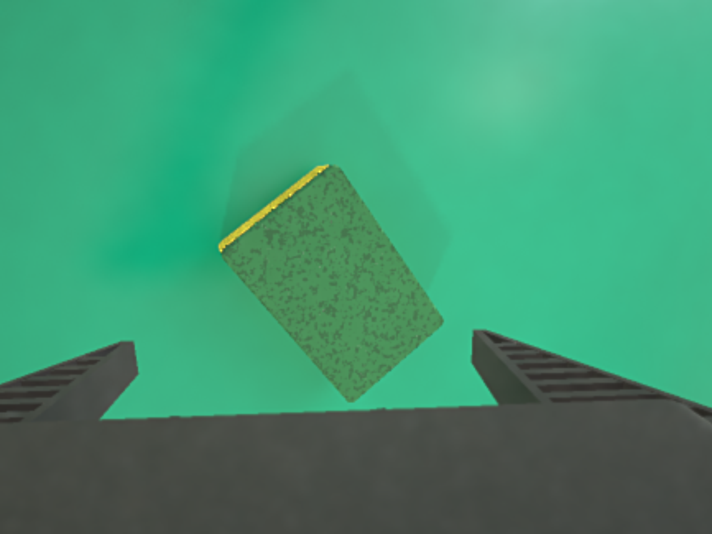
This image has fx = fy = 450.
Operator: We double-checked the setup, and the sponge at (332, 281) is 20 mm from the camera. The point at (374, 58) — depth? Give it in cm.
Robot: Approximately 21.5 cm.
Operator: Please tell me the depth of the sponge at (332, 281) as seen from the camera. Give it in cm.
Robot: That 20 mm doesn't fit this picture. I'd estimate 20 cm.
